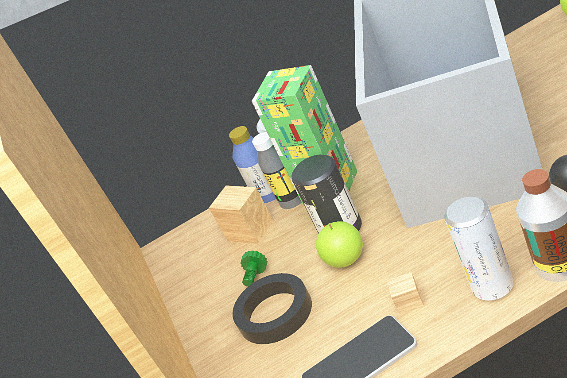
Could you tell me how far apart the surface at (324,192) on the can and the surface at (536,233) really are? 12.3 inches
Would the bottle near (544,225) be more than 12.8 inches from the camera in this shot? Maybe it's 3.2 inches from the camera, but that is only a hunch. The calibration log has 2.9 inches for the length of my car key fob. yes
